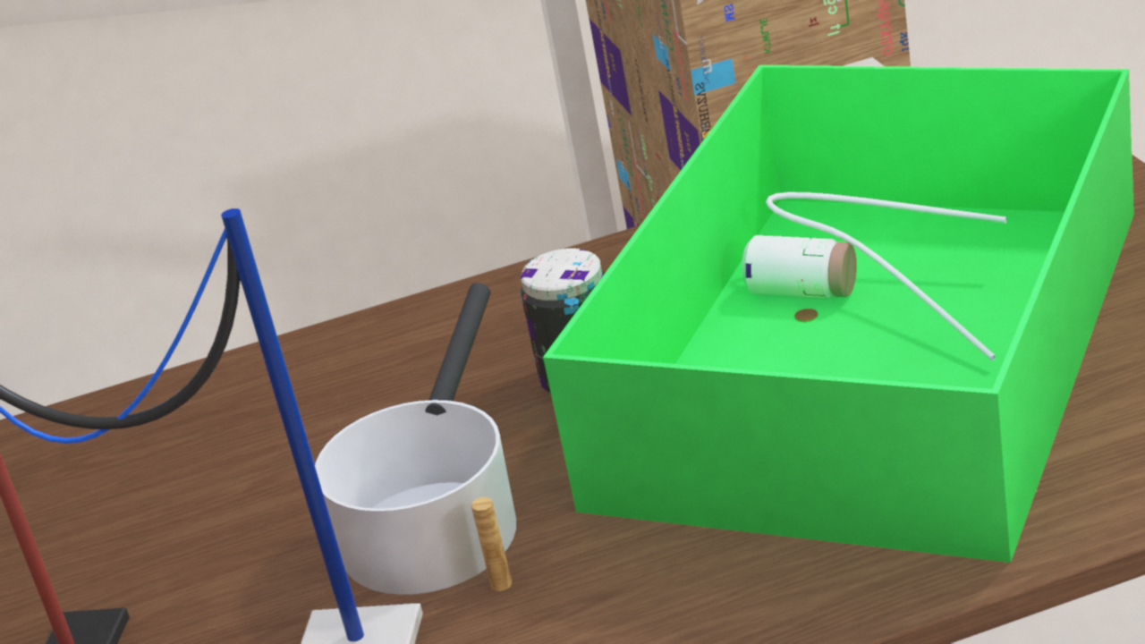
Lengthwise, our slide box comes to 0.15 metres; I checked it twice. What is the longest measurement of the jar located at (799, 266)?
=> The span of the jar located at (799, 266) along its longest direction is 0.12 metres.
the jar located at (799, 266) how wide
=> The width of the jar located at (799, 266) is 0.06 metres.
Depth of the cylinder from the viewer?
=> The cylinder has a depth from the camera of 1.7 metres.
